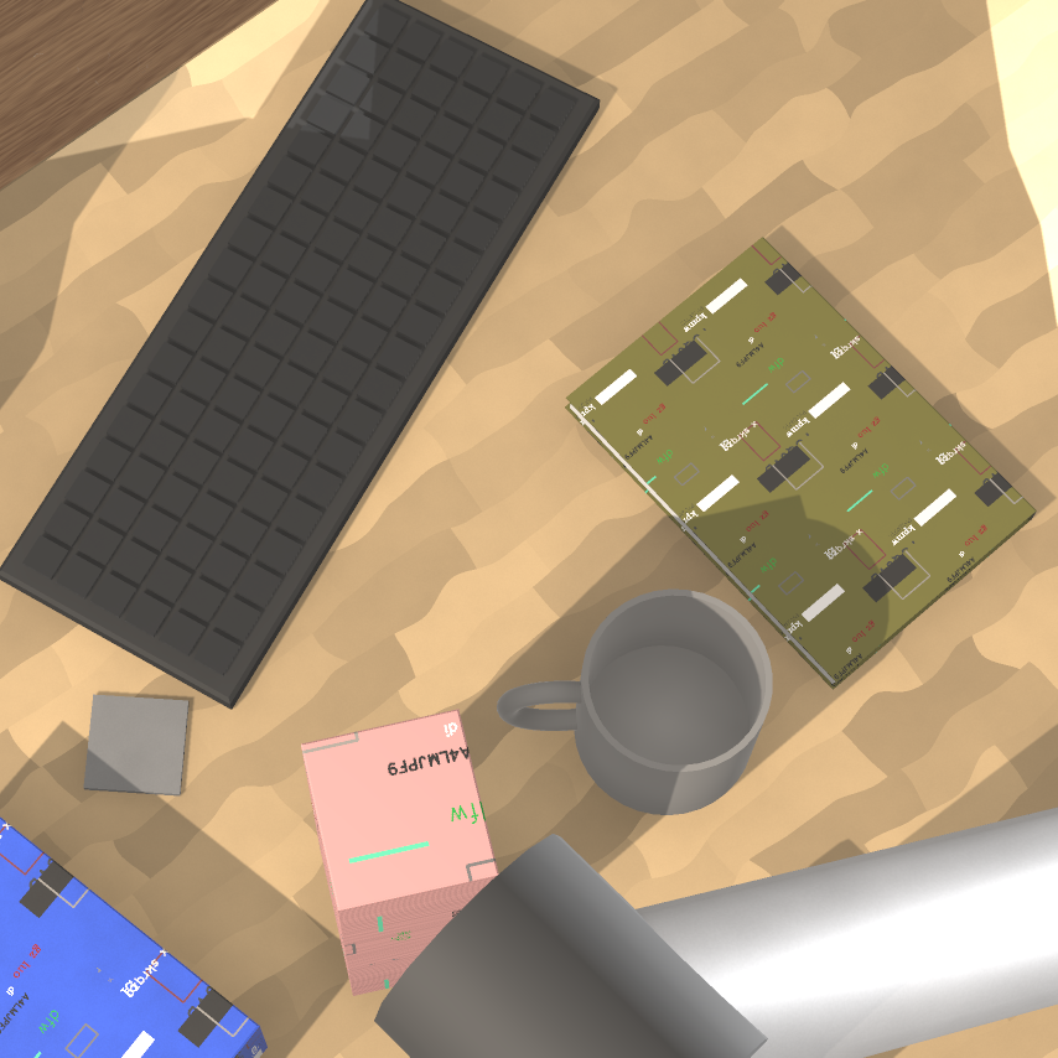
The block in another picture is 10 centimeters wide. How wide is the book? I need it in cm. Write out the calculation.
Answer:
Distance from the camera: about 138.8 cm
Opposite edges: (701, 551), (893, 368)
Span in the image = sqrt((893 - 701)^2 + (551 - 368)^2) = 265 px
Focal length: about 2930 px
Real span = distance from the camera * span in the image / focal length = 138.8 * 265 / 2930 = 12.6 cm
